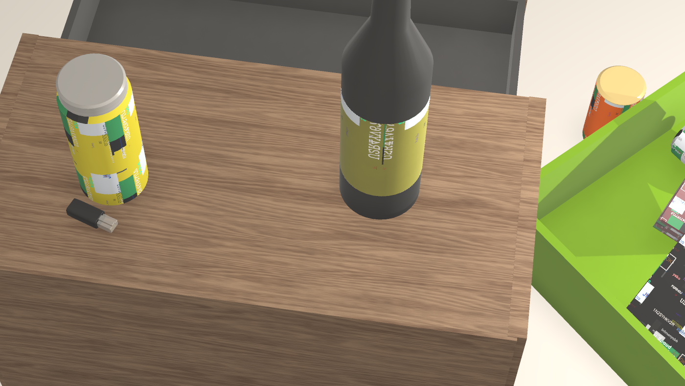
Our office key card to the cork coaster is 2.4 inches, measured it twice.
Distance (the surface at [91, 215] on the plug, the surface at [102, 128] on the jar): 4.6 inches
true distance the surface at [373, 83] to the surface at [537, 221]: 24.4 inches
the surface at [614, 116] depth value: 69.3 inches
